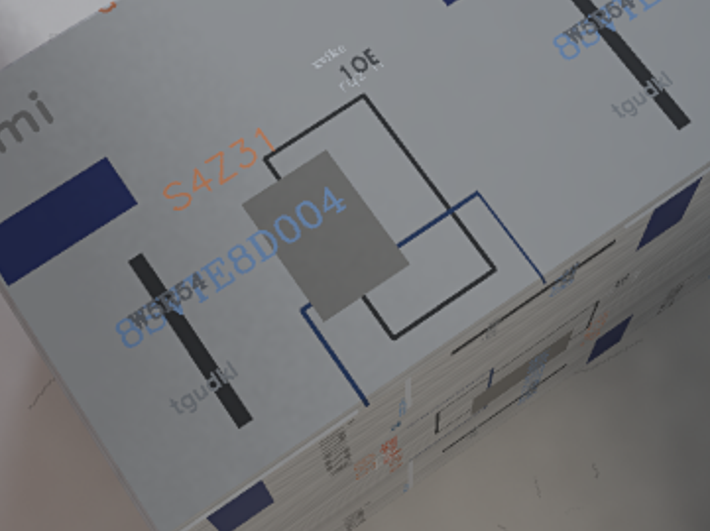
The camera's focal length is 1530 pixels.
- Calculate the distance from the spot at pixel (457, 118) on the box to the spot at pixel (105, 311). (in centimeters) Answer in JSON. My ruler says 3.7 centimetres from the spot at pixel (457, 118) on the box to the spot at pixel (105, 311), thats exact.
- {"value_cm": 3.7}
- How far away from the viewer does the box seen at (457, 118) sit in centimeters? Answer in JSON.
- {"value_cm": 14.3}
